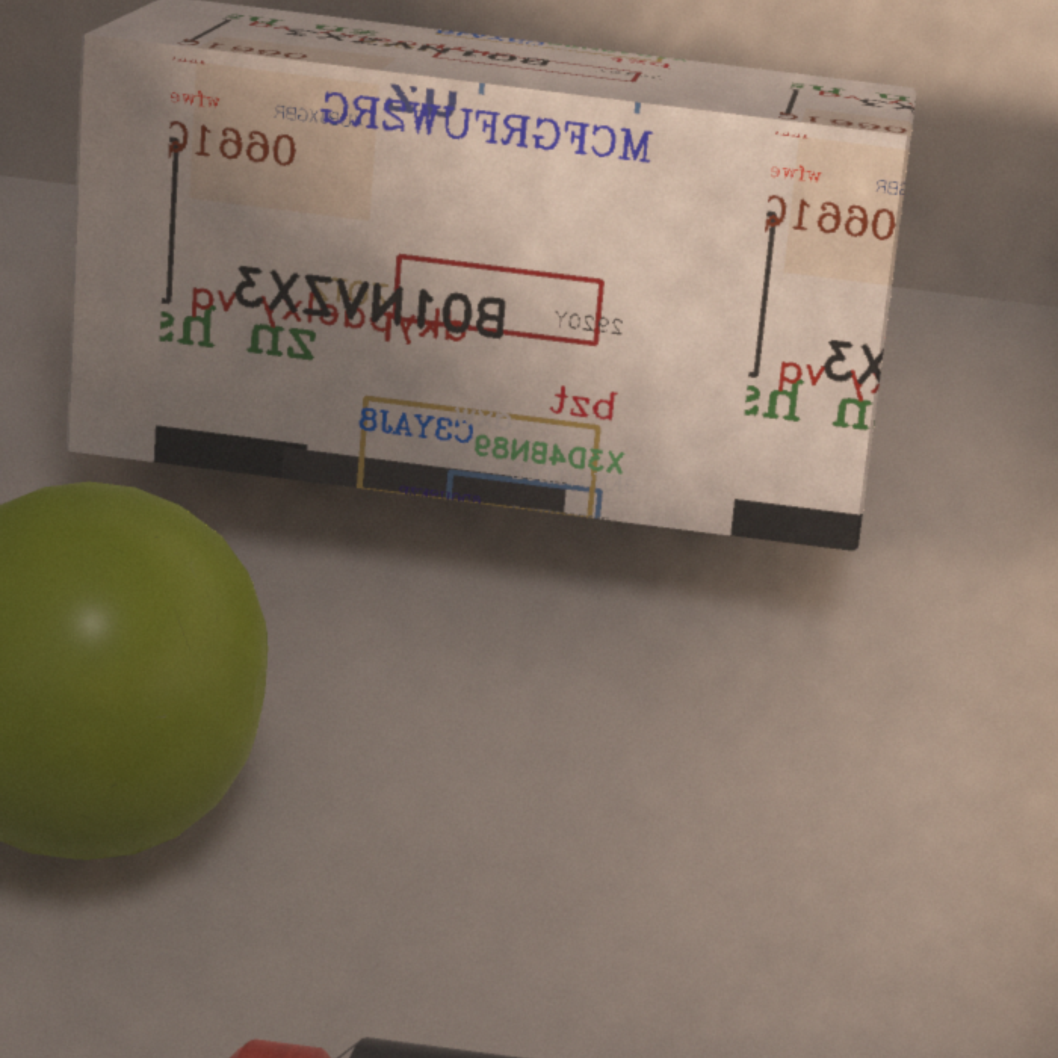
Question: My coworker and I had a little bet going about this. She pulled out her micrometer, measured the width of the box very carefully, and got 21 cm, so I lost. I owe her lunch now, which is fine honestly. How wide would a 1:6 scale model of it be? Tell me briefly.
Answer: That would be 3.5 cm.

